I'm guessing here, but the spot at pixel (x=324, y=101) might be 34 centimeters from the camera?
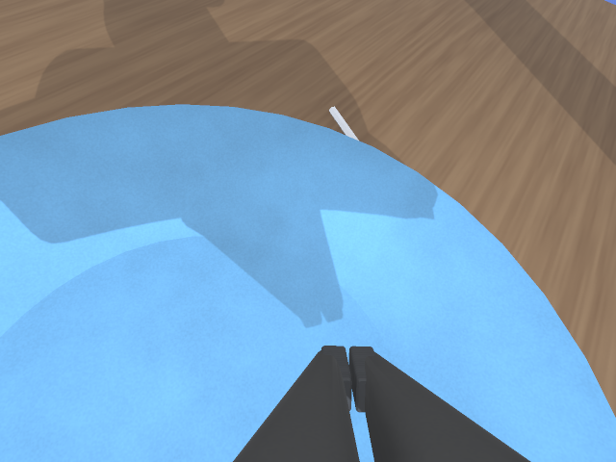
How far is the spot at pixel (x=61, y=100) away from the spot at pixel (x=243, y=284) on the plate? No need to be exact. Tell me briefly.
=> Approximately 13 centimeters.
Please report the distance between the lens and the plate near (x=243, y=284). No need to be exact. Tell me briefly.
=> It's roughly 11 centimeters from the lens.
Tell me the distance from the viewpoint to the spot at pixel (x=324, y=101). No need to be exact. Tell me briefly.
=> Roughly 18 centimeters.
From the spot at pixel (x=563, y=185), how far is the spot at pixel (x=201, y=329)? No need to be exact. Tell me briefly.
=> It comes to 19 centimeters.
